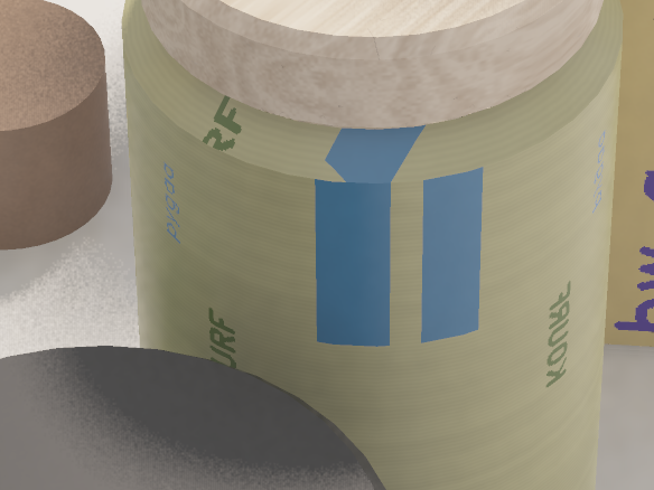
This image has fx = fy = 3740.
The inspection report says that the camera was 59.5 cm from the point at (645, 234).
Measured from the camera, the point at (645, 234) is 59.5 cm away.
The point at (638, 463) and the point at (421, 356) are 10.8 cm apart.
